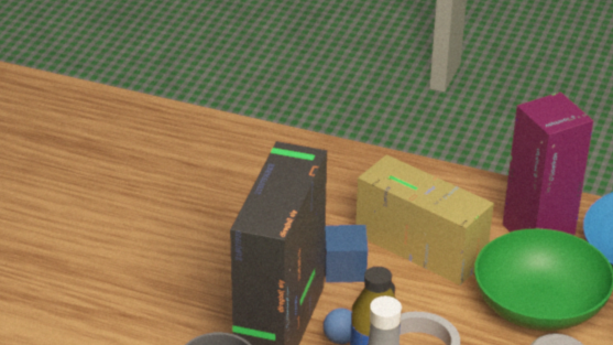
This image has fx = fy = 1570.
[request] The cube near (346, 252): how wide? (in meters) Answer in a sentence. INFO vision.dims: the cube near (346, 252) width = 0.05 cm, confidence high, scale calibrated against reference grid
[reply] Roughly 0.05 metres. The 0.05 cm figure must have the wrong number or unit.
